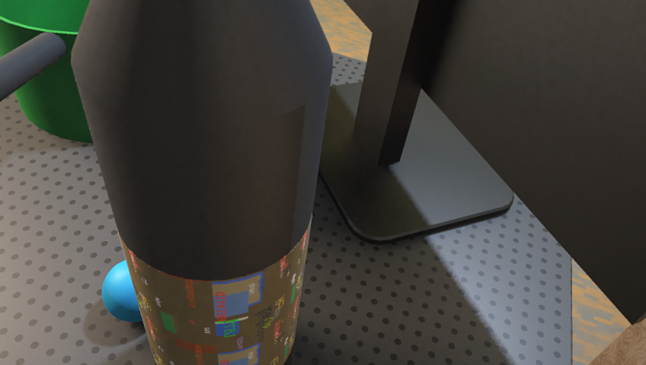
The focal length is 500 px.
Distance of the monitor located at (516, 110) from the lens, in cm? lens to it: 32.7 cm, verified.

32.7 cm.

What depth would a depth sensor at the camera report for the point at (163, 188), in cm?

Roughly 16.2 cm.

